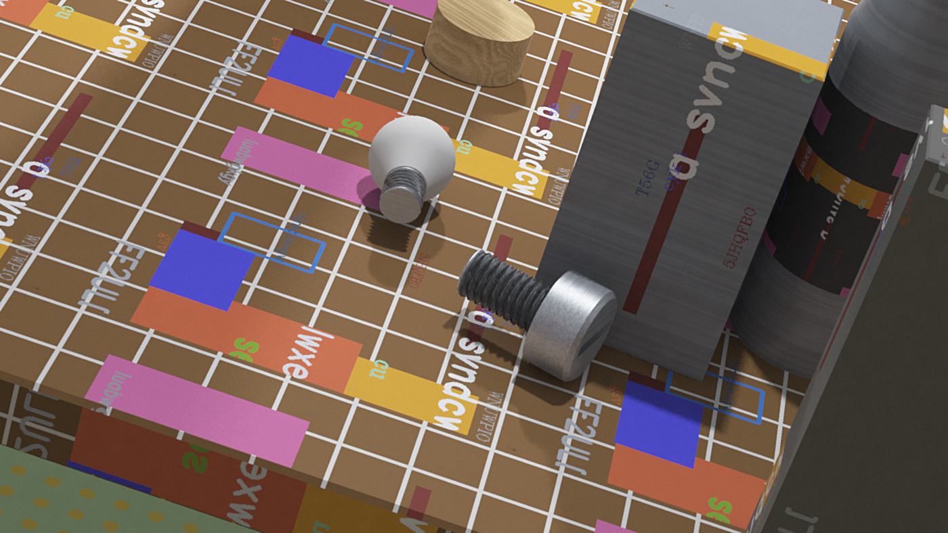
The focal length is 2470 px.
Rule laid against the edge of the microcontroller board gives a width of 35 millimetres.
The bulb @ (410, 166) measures 34 millimetres across.
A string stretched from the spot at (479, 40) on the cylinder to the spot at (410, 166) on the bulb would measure 133 millimetres.
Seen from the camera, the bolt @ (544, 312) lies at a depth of 899 millimetres.
